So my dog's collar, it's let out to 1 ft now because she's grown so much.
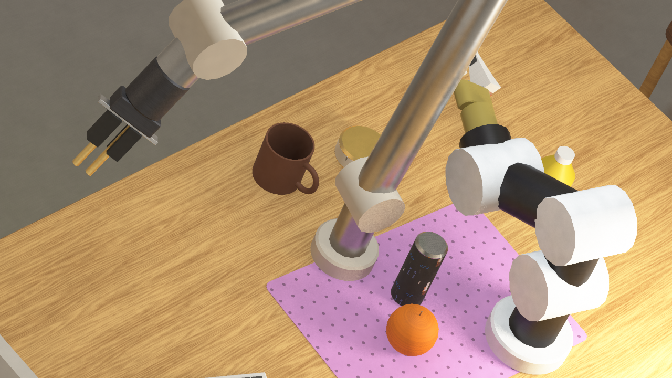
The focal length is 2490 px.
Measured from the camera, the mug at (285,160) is 12.8 ft away.
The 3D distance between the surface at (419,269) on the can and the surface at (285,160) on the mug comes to 0.9 ft.
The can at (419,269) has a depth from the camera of 12.5 ft.
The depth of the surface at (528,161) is 12.4 ft.
